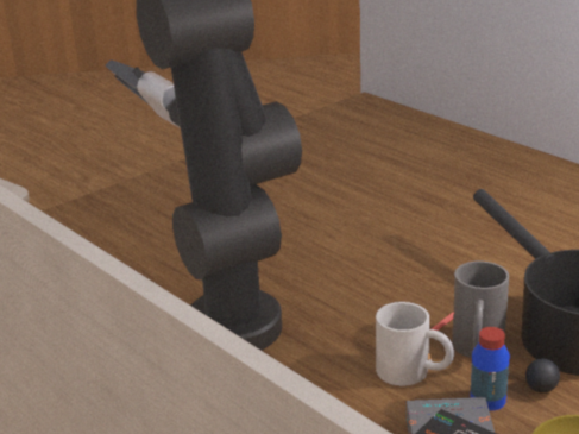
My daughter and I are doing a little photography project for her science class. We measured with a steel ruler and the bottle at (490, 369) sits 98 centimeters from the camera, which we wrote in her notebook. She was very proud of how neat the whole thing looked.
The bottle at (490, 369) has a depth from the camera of 98 centimeters.
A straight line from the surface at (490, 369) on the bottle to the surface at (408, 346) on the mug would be 9 centimeters long.
